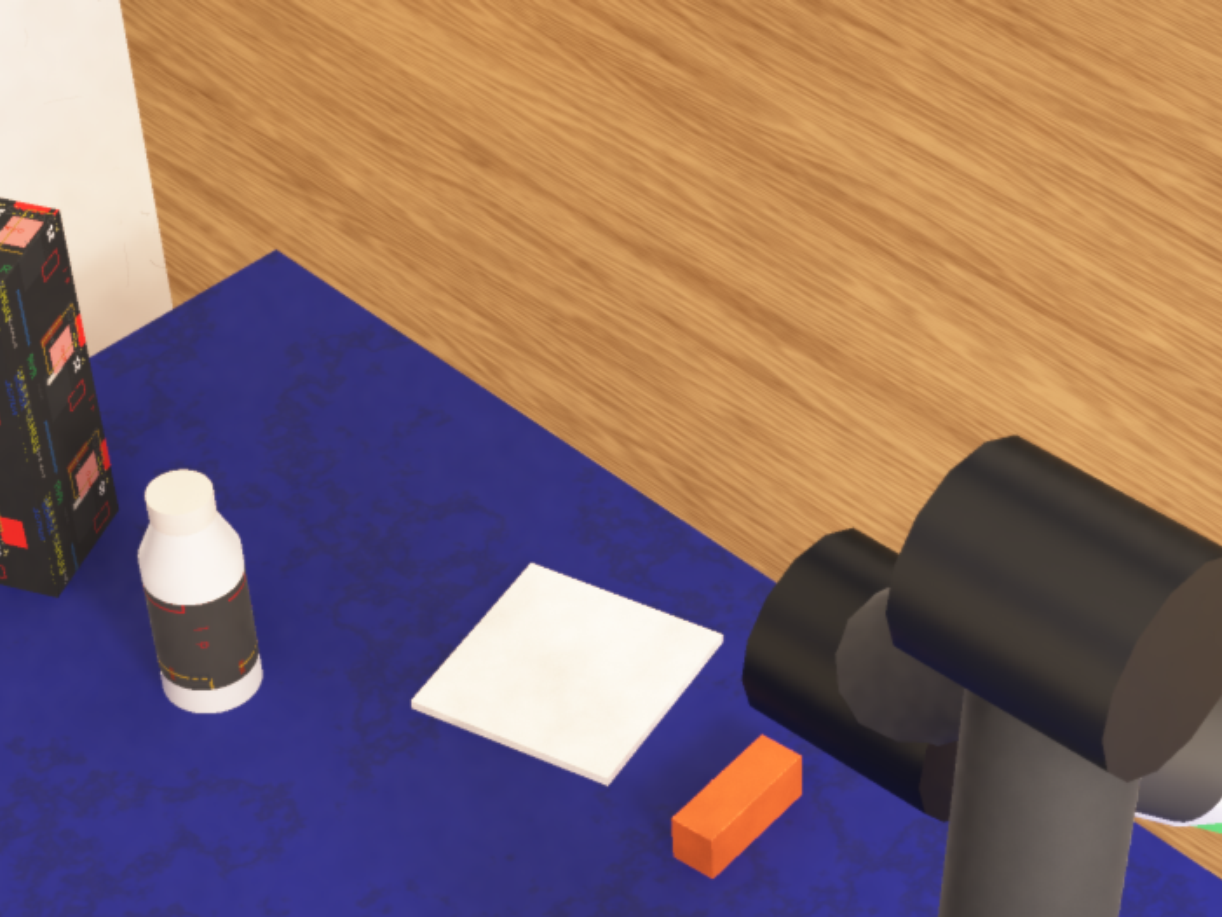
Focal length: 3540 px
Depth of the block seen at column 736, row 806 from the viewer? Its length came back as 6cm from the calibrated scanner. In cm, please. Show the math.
True span ≈ 6.0 cm (given)
Edges: (680, 859), (793, 753)
Span in the image = √((793 − 680)² + (859 − 753)²) = 155 px
Depth = focal length × true span / span in the image = 3540 × 6.0 / 155 = 137.0 cm
